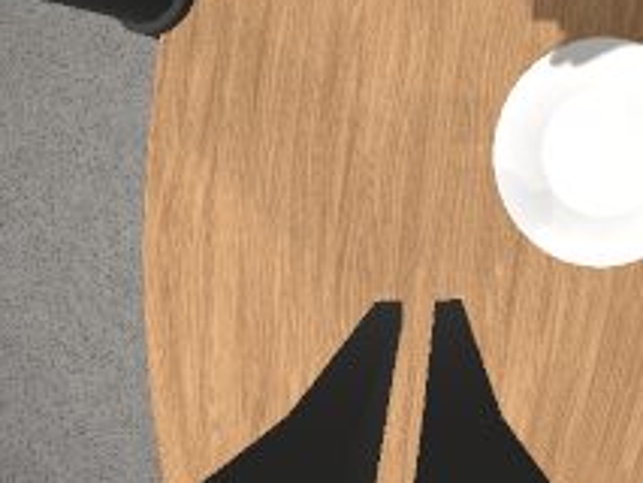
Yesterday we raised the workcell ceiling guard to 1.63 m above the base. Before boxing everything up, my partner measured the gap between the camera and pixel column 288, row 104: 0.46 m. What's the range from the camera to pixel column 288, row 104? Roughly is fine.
Based on your figure, 0.46 m.
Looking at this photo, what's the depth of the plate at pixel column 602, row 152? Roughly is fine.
Depth: 0.4 m.
